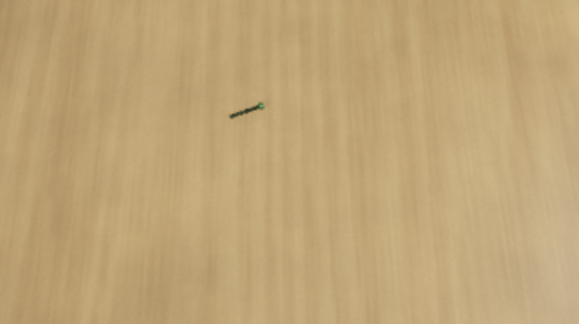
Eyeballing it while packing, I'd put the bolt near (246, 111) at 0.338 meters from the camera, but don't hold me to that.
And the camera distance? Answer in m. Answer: It's about 0.402 meters away.
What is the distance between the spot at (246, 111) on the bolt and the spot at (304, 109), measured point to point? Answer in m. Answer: The distance is about 0.034 meters.
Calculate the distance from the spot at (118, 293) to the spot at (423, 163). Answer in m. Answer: About 0.18 meters.
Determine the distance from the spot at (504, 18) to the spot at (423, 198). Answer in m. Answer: roughly 0.13 meters
